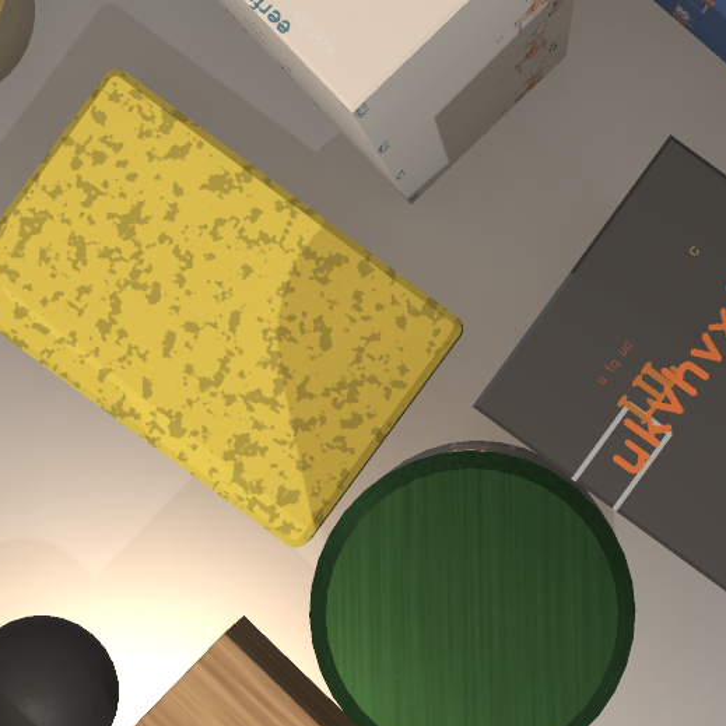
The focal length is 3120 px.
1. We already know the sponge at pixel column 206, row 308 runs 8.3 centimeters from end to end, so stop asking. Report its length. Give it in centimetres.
8.3
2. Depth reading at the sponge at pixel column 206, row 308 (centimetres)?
59.1
